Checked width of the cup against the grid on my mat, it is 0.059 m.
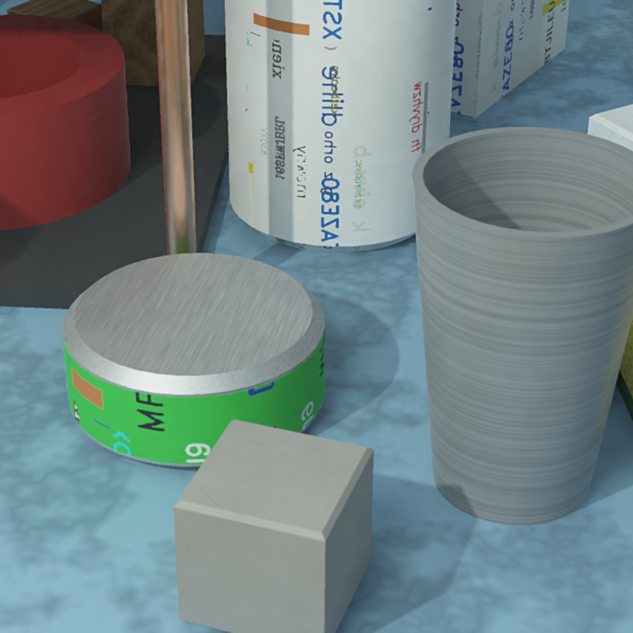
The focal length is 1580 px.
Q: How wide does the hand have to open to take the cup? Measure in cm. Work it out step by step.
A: True size: about 5.9 cm, as given
There's nothing to calculate: the width is 5.9 cm.
